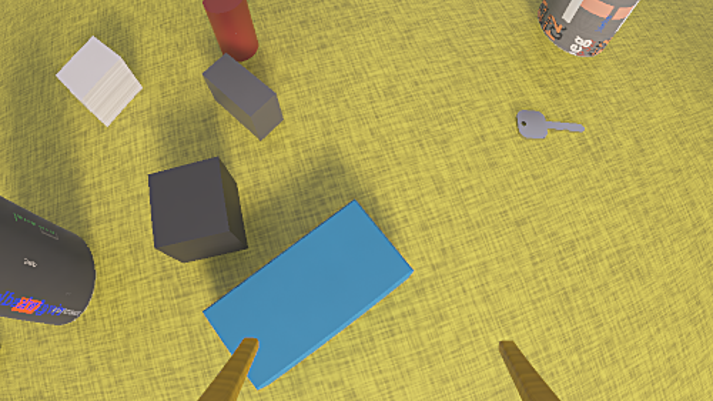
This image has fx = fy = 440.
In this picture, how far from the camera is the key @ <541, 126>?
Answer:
approximately 294 mm
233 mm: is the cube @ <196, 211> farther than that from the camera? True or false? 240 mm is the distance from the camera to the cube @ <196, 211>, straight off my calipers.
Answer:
true
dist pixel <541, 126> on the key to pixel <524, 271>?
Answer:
approximately 110 mm
